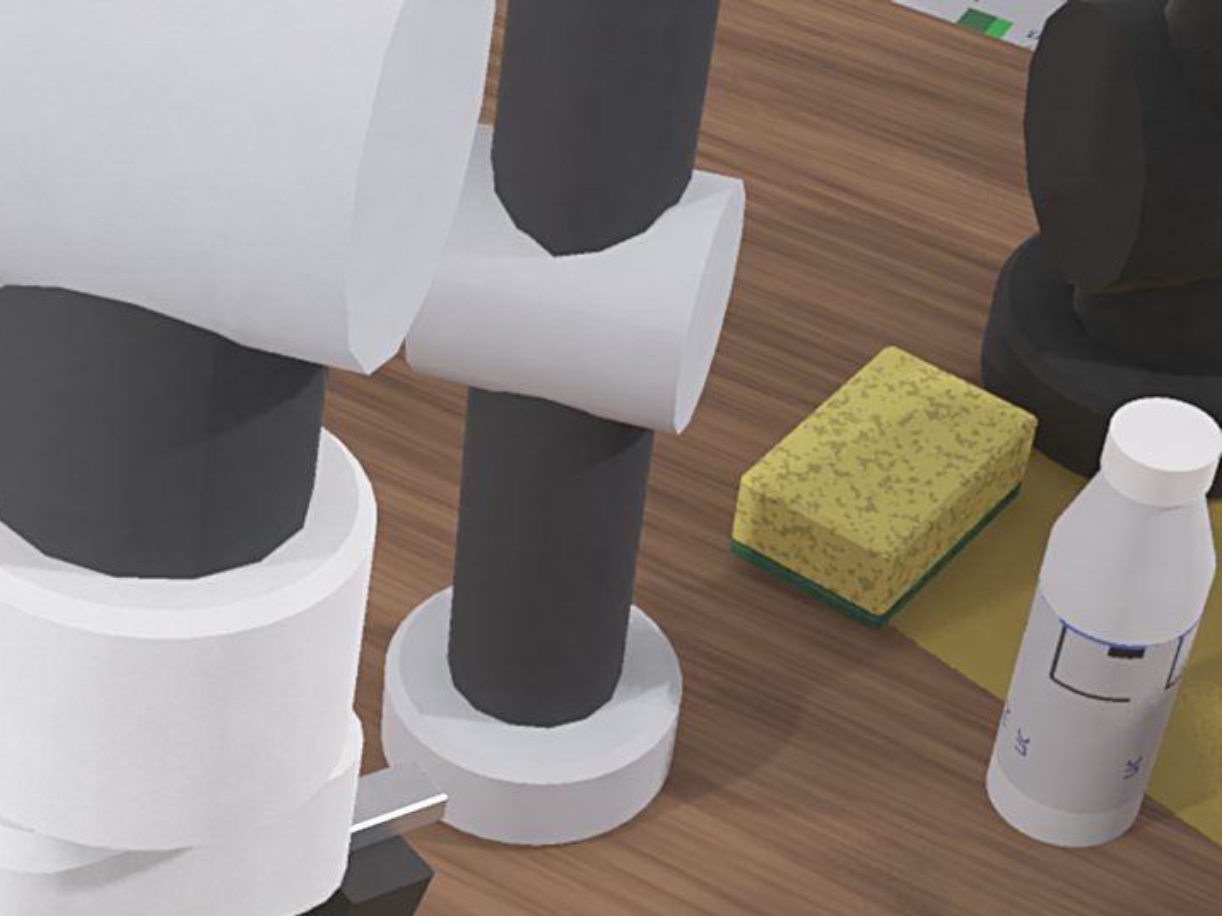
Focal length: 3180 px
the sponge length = 94 mm
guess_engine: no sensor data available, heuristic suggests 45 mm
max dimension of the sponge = 94 mm
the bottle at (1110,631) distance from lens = 895 mm
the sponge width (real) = 64 mm
